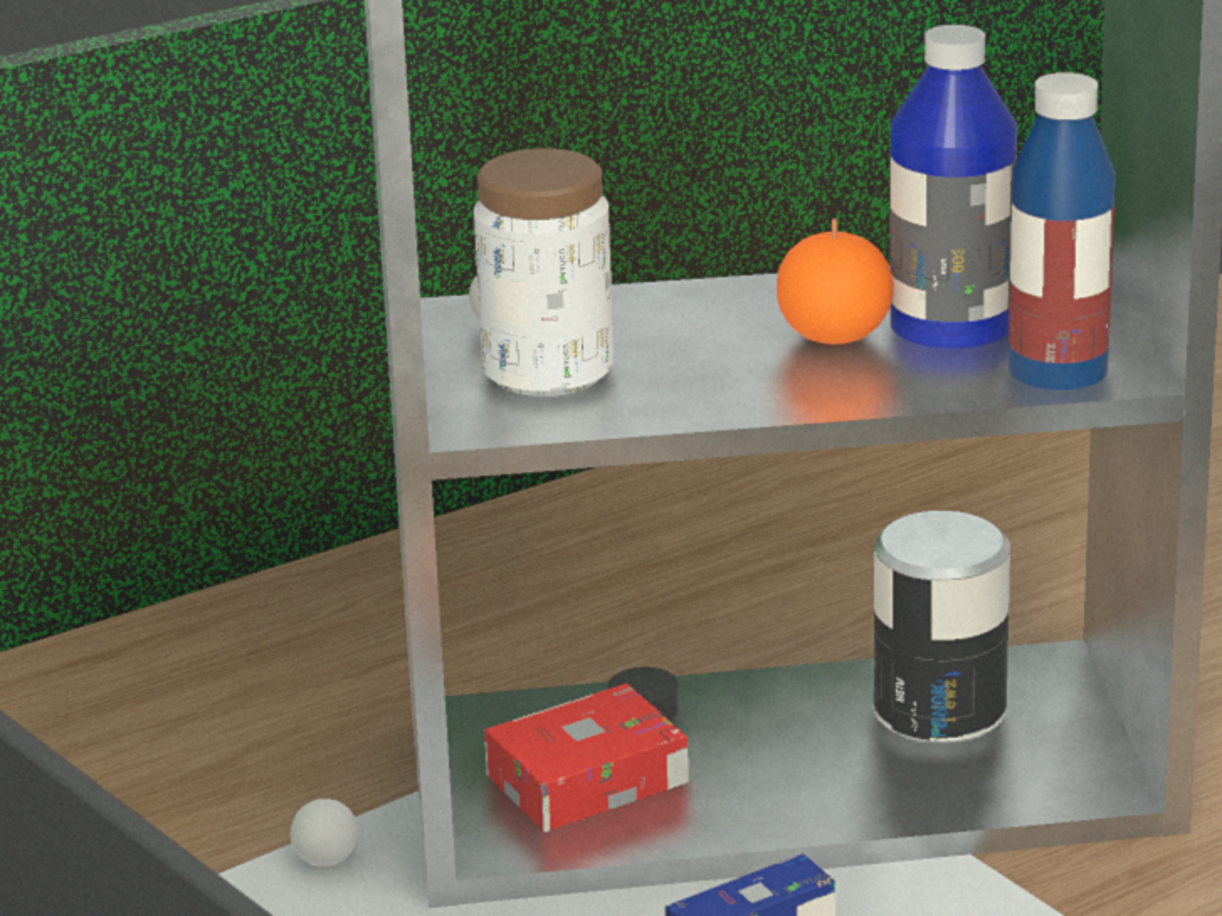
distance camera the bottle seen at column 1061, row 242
1.56 m.
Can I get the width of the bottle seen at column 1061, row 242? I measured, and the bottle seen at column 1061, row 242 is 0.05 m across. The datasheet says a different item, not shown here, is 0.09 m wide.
0.05 m.
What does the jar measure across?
0.07 m.
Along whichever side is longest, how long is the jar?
0.12 m.
